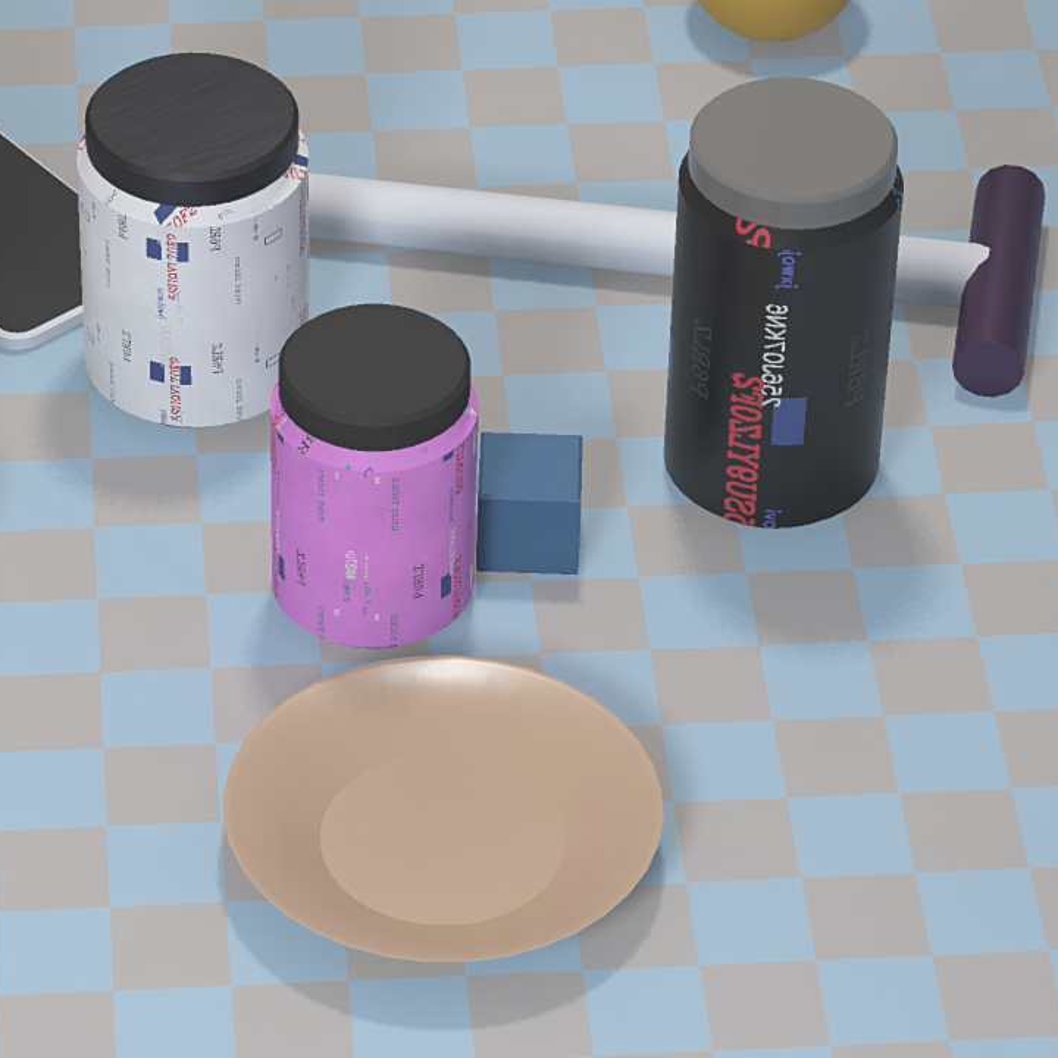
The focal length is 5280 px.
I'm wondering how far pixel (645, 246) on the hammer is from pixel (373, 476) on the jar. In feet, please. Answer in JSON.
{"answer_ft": 0.8}
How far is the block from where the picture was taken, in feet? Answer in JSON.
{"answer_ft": 6.2}
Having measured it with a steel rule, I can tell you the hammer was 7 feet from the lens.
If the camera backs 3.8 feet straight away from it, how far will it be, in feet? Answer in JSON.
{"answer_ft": 10.8}
